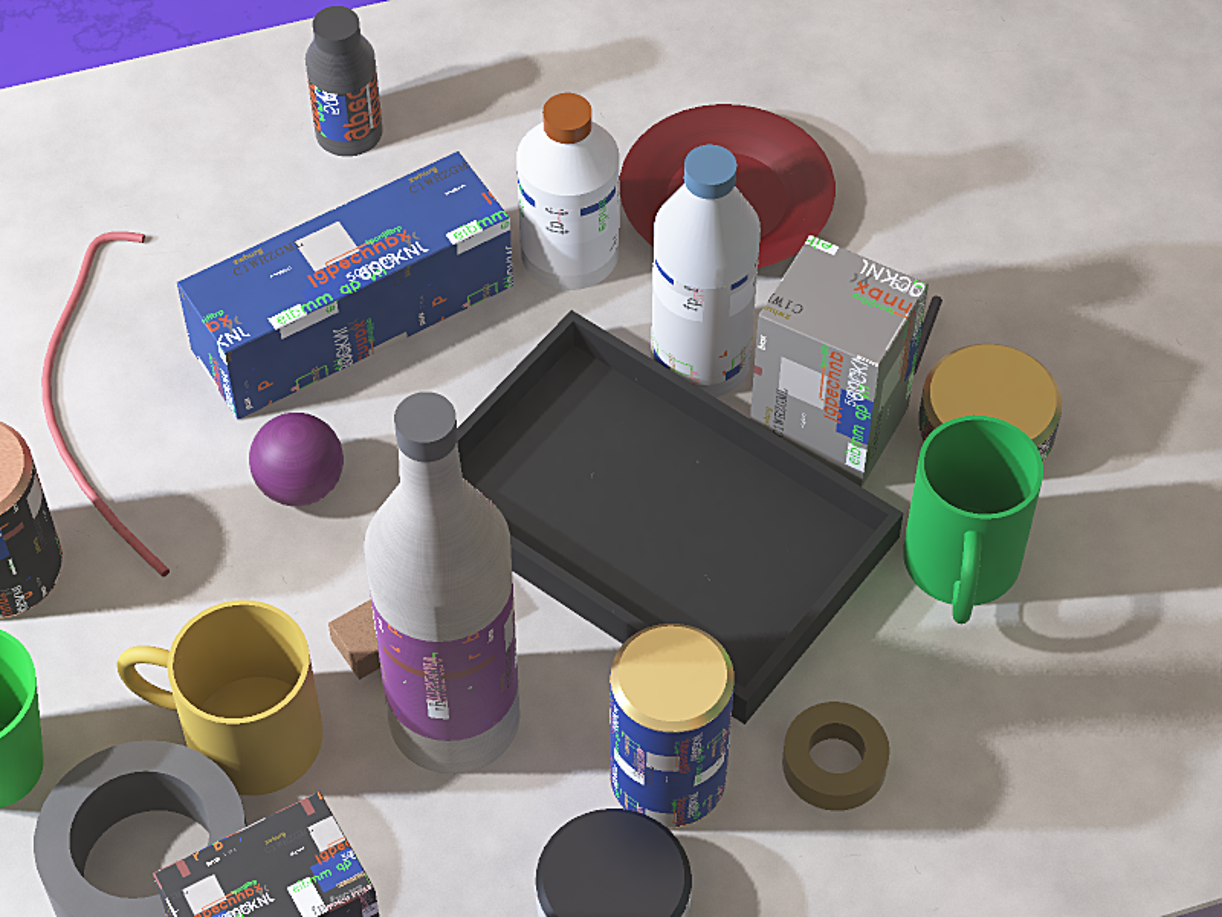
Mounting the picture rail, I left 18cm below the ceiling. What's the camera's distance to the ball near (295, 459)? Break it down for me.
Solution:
True span ≈ 5.5 cm
Endpoints: (249, 459), (342, 459)
Span in pixels = 342 - 249 = 93 px
Focal length ≈ 2660 px
Depth = focal length * true span / span in pixels = 2660 * 5.5 / 93 = 157.3 cm
